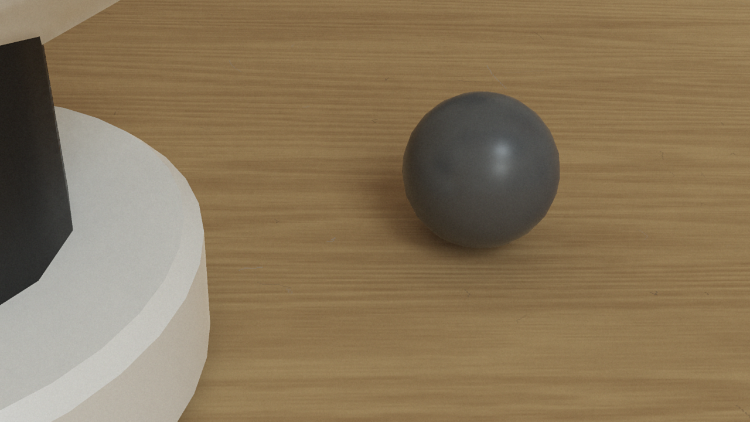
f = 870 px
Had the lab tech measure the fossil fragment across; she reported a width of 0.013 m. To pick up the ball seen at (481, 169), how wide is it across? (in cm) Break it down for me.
Distance ≈ 23.0 cm
Edge pixels: (425, 225), (536, 113)
Size in the image = √((536 - 425)² + (225 - 113)²) = 158 px
Actual size = distance · size in the image / focal length = 23.0 · 158 / 870 = 4.2 cm
